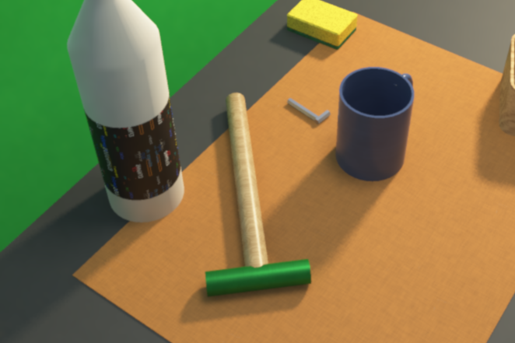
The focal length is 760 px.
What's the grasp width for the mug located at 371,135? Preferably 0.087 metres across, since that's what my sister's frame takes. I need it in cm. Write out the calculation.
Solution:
Depth ~ 88.2 cm
Endpoints: (337, 121), (409, 126)
Apparent size = sqrt((409 - 337)**2 + (126 - 121)**2) = 72 px
Physical size = depth * apparent size / focal length = 88.2 * 72 / 760 = 8.4 cm
